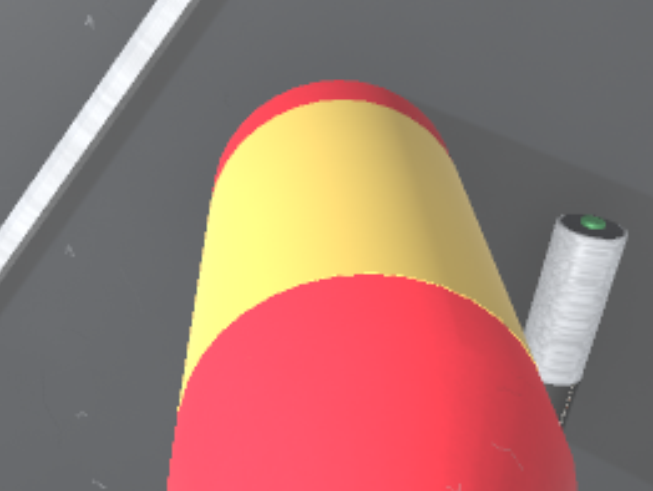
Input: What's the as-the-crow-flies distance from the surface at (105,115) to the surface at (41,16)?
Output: 24 mm
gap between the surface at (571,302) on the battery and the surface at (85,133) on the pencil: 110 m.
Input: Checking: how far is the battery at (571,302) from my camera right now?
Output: 245 mm
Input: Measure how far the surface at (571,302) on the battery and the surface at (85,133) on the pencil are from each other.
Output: 110 m can't be right. It looks like about 108 mm.
